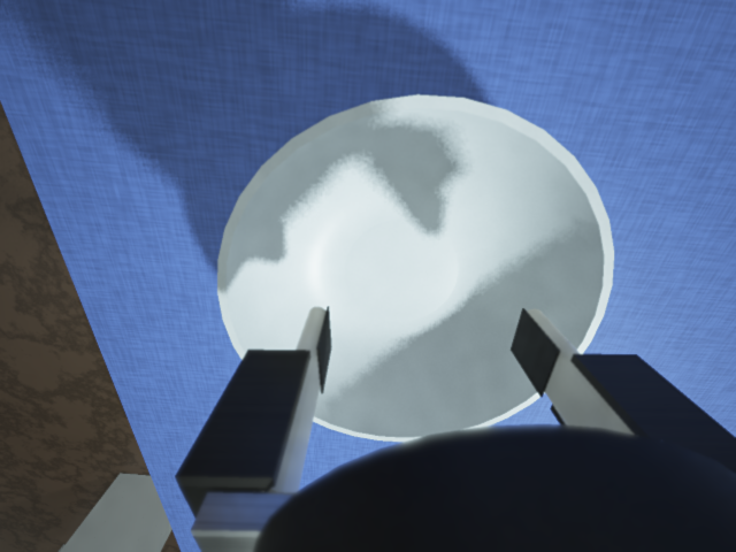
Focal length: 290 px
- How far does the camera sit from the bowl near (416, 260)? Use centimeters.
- approx. 13.8cm
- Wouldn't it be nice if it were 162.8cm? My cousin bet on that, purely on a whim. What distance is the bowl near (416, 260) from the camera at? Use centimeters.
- approx. 13.8cm
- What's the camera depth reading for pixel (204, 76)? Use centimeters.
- approx. 11.1cm
